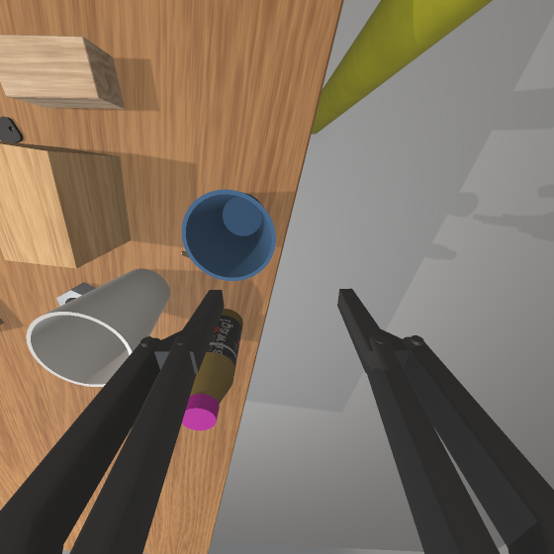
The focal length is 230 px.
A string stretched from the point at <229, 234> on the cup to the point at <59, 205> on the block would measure 5.2 in.
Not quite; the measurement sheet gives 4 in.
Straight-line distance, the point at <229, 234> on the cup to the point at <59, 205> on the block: 4 in.
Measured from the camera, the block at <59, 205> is 5 in away.
